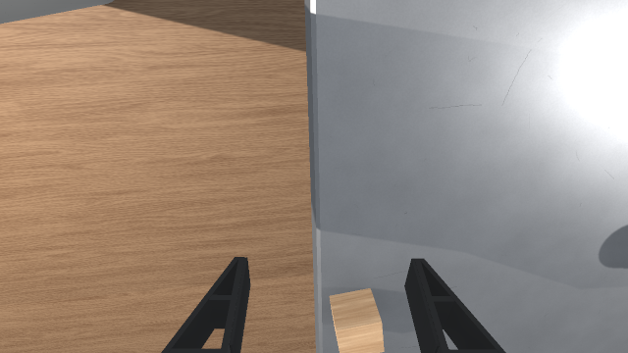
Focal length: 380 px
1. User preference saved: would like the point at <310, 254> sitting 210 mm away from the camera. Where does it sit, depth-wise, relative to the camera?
around 1054 mm
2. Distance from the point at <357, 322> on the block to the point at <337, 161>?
around 92 mm
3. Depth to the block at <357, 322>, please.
around 211 mm
